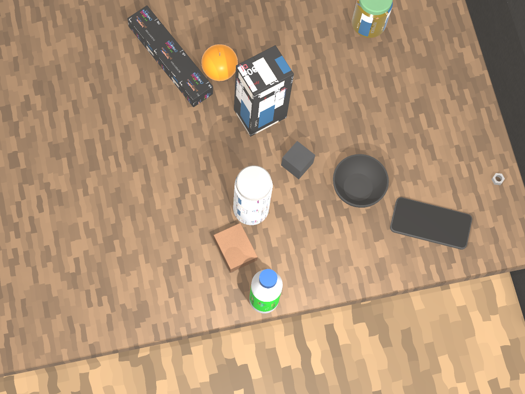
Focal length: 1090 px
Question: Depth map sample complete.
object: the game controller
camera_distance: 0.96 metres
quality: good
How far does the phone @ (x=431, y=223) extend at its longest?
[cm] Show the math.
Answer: Depth ≈ 198.4 cm
Opposite edges: (393, 213), (469, 232)
Apparent size = sqrt((469 - 393)^2 + (232 - 213)^2) = 78 px
Physical size = depth * apparent size / focal length = 198.4 * 78 / 1090 = 14.2 cm
